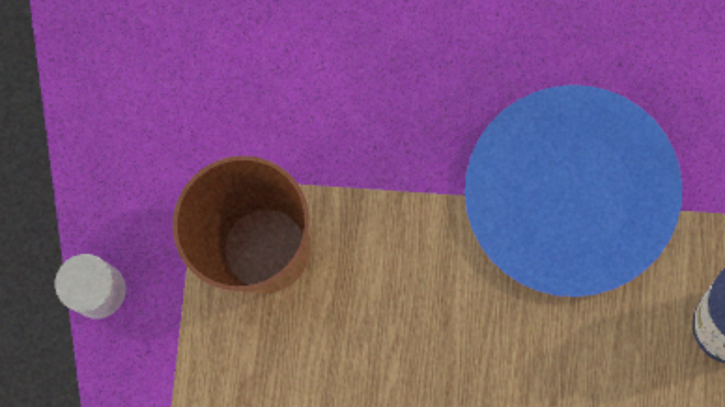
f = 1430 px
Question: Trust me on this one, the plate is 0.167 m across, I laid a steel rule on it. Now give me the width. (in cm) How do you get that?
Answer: Actual size ~ 16.7 cm, as given
So the width is 16.7 cm.
